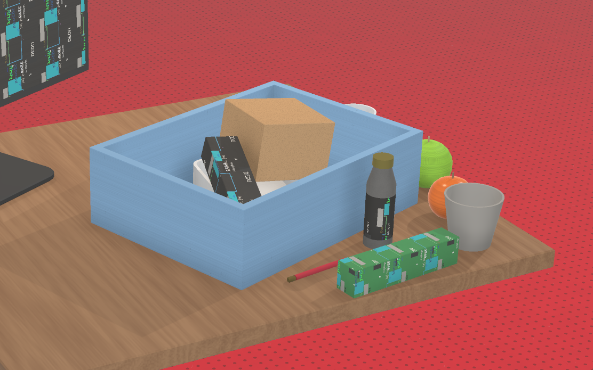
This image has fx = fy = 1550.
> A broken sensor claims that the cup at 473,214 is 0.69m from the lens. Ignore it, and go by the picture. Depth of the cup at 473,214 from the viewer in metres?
Roughly 2.19m.
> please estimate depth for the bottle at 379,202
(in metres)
Roughly 2.19m.
